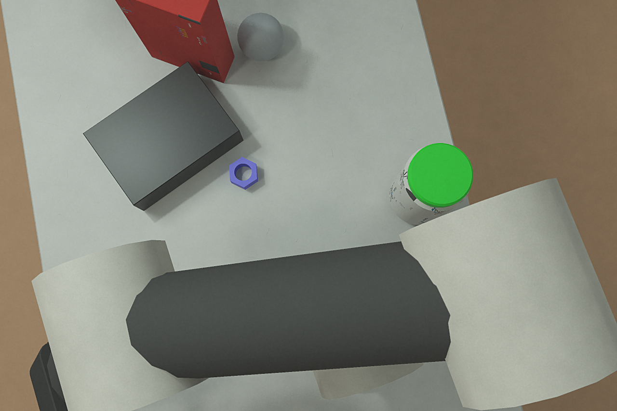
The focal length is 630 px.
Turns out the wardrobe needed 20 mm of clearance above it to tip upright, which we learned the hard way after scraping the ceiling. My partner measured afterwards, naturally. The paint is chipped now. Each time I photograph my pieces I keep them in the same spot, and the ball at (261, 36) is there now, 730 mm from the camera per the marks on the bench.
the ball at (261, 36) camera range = 730 mm
